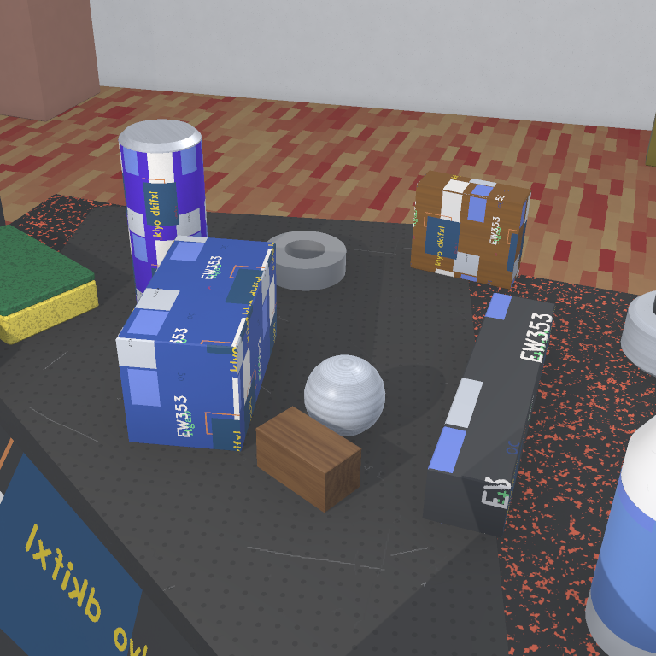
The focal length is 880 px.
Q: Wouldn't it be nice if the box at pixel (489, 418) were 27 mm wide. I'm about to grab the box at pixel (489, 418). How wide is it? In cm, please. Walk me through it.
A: Distance ≈ 49.6 cm
Edge pixels: (453, 402), (528, 421)
Size in pixels = √((528 - 453)² + (421 - 402)²) = 77 px
Actual size = distance × size in pixels / focal length = 49.6 × 77 / 880 = 4.3 cm
